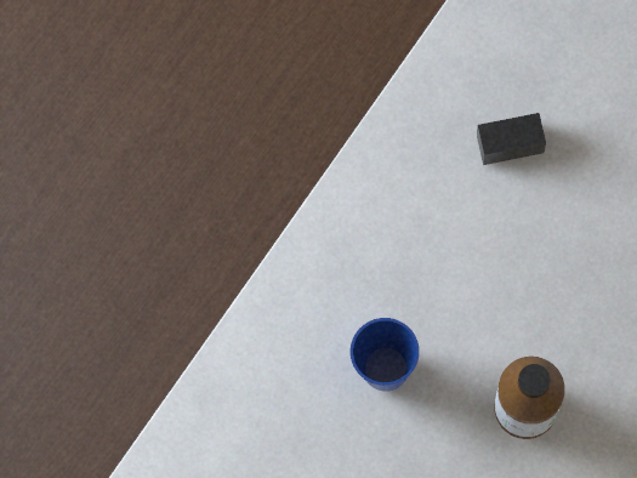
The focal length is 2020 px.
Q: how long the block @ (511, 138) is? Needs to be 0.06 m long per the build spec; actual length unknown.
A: 0.07 m.
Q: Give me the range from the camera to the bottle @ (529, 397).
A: 1.89 m.
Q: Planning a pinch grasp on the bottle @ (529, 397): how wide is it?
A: 0.06 m.
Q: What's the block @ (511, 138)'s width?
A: 0.04 m.
